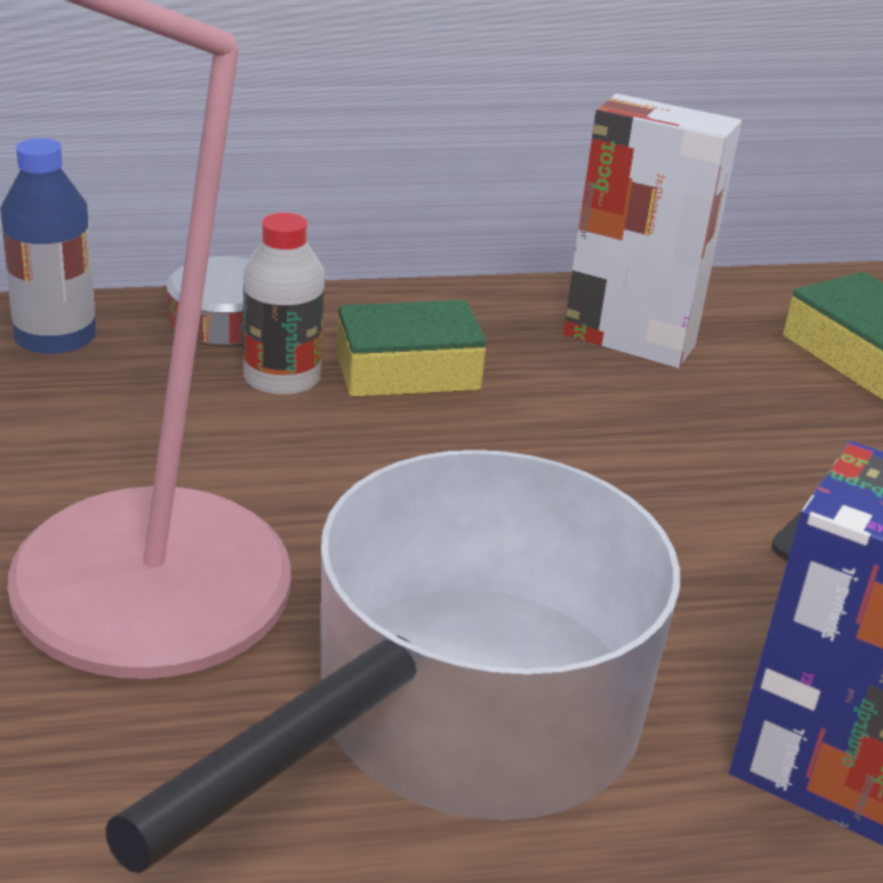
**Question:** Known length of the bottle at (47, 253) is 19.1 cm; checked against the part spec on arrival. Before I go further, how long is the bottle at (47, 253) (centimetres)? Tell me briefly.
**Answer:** From what you told me, 19.1 centimeters.

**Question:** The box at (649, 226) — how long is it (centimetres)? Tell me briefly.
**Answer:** 22.7 centimeters.

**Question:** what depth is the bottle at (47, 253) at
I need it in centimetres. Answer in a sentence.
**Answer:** It's 119.6 centimeters away.

